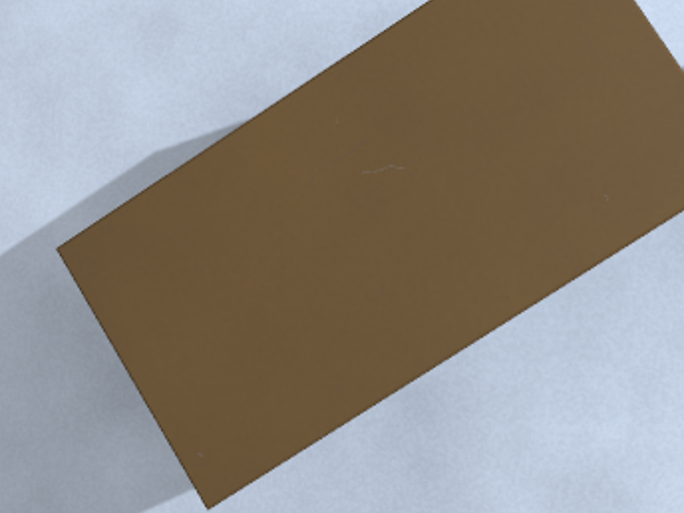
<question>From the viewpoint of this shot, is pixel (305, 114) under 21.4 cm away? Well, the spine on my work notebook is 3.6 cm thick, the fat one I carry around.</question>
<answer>yes</answer>
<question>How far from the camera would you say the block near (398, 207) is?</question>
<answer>16 cm</answer>
